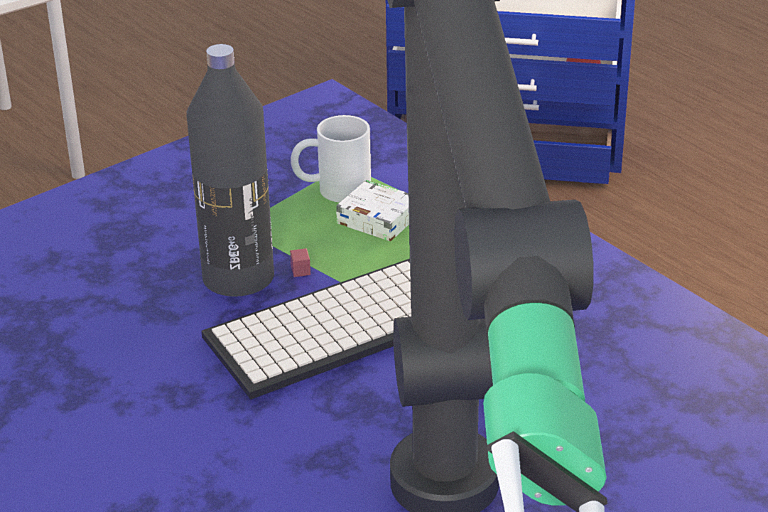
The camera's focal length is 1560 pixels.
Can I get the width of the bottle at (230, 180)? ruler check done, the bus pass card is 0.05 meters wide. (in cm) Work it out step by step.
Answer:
Depth ≈ 181.4 cm
Endpoints: (192, 172), (266, 167)
Size in pixels = √((266 - 192)² + (172 - 167)²) = 74 px
Actual size = depth × size in pixels / focal length = 181.4 × 74 / 1560 = 8.6 cm
